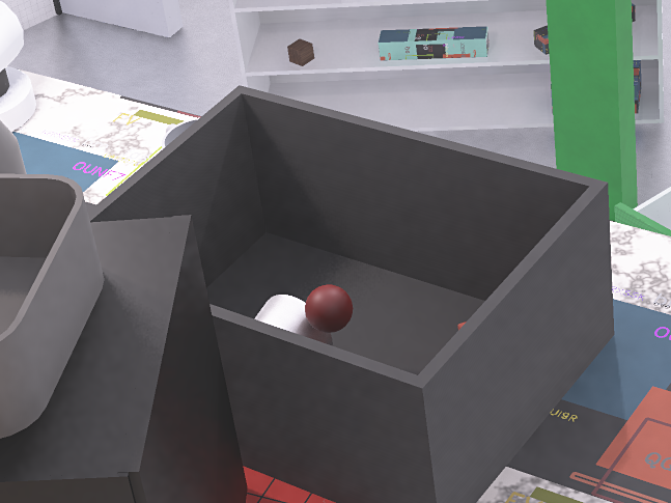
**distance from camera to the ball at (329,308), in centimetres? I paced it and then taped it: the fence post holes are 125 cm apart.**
166

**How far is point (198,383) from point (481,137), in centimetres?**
233

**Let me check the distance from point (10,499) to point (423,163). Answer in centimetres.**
62

